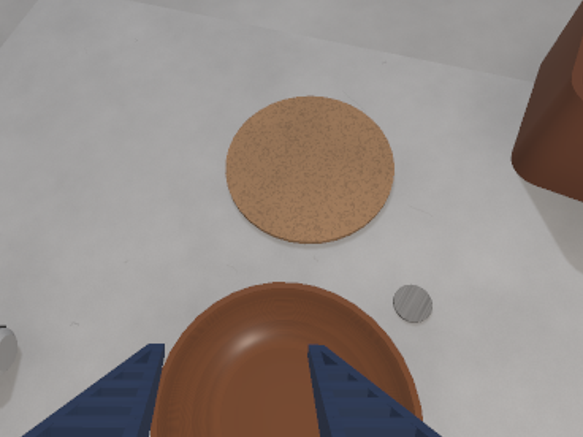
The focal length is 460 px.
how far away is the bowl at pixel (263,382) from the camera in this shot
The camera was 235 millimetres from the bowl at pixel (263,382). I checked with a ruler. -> 235 millimetres
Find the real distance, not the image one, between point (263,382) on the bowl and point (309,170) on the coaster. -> 123 millimetres
